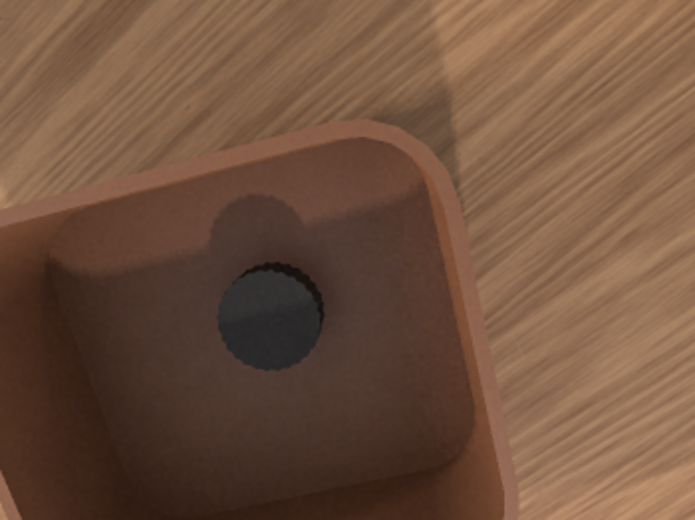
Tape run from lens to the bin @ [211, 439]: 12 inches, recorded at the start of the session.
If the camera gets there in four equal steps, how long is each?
3 inches
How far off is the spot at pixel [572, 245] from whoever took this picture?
roughly 11.2 inches
